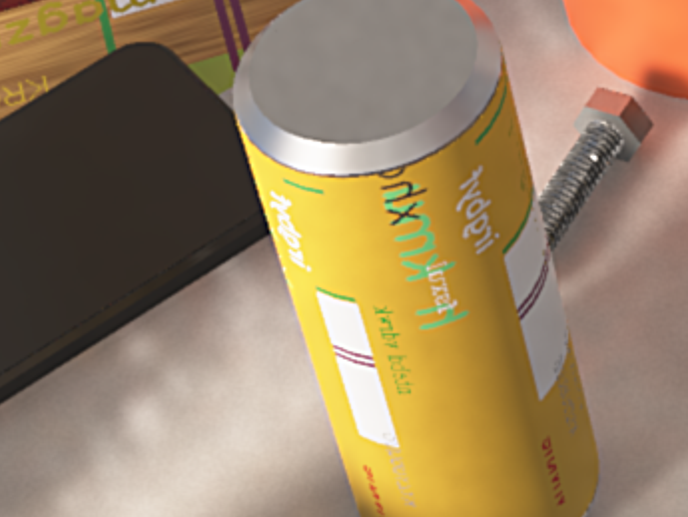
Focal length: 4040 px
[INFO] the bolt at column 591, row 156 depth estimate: 91.9 cm
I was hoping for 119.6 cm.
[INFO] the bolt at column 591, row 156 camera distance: 91.9 cm
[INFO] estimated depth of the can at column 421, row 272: 78.3 cm
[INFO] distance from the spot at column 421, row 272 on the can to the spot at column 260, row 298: 14.6 cm
